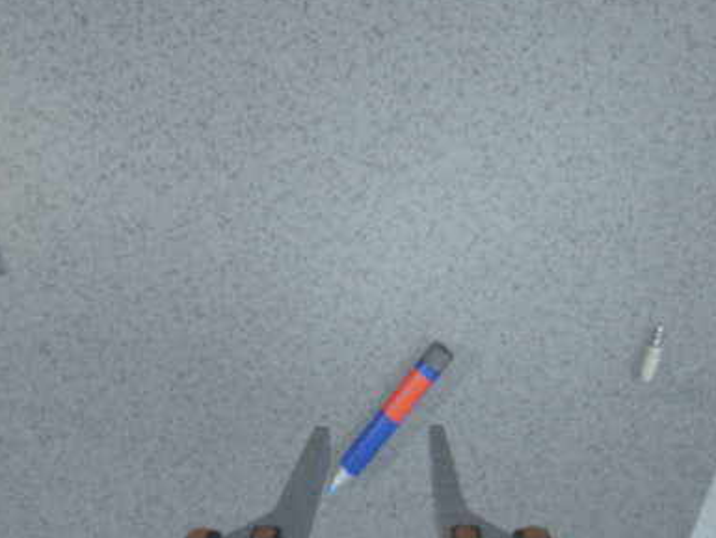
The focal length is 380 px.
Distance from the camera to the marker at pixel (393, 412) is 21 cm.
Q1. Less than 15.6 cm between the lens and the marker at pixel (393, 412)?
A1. No

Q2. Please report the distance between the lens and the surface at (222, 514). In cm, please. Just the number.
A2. 24.8

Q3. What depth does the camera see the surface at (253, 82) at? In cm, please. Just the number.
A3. 19.8

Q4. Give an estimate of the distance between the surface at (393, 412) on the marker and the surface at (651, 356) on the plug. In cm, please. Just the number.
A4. 15.2

